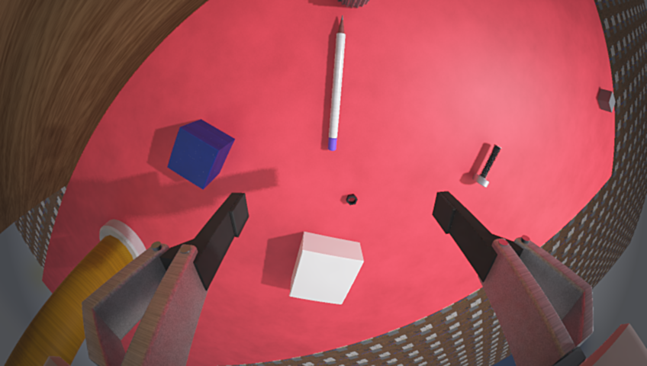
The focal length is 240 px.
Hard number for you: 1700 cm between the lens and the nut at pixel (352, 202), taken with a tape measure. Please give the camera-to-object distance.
Roughly 22.6 cm. The 1700 cm figure must have the wrong number or unit.
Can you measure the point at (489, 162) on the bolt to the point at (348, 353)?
200 cm
